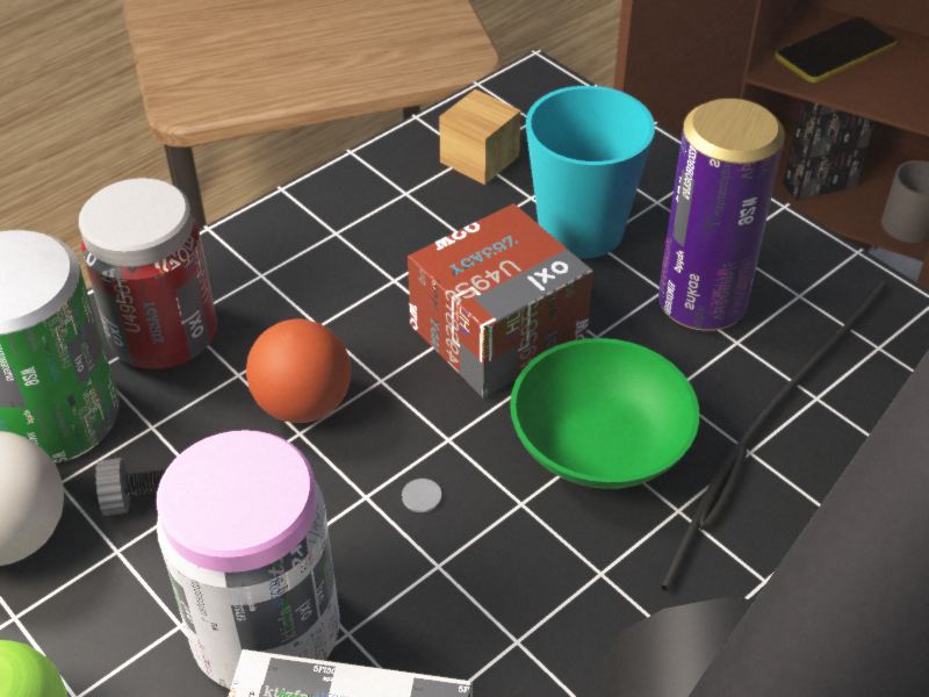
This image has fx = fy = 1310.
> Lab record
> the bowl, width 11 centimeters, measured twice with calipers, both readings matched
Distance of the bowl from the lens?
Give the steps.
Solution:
Actual size ≈ 11.0 cm (your figure)
Edges: (511, 413), (698, 413)
Apparent size = 698 − 511 = 187 px
Distance from the camera = focal length × actual size / apparent size = 1310 × 11.0 / 187 = 77.1 cm
